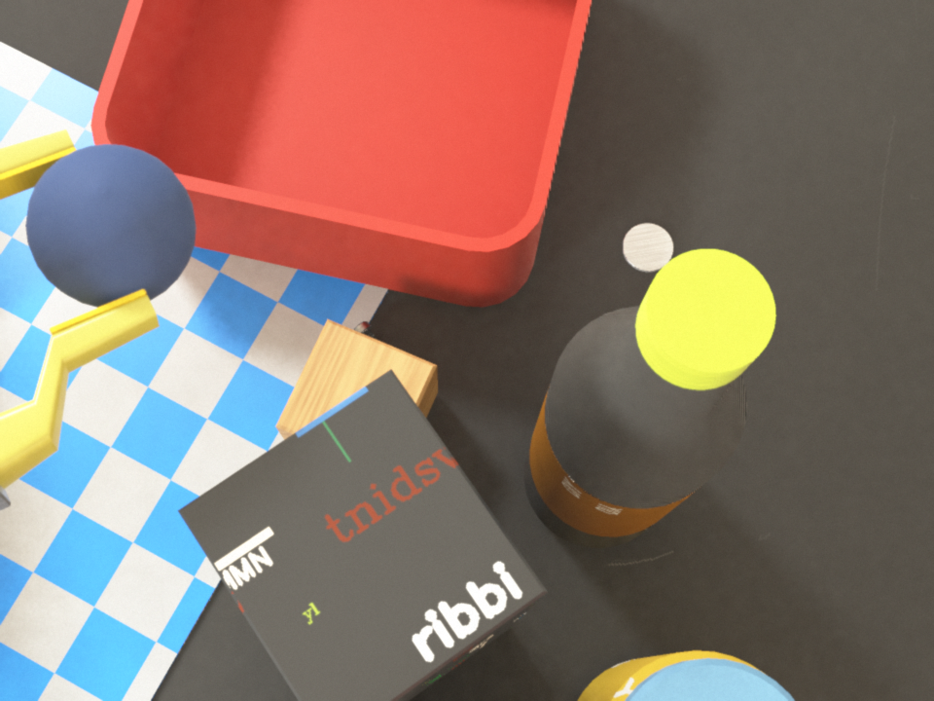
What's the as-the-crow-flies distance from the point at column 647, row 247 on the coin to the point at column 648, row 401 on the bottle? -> Around 22.2 centimeters
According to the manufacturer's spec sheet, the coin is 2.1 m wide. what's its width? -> Roughly 2.1 centimeters. The 2.1 m figure must have the wrong number or unit.
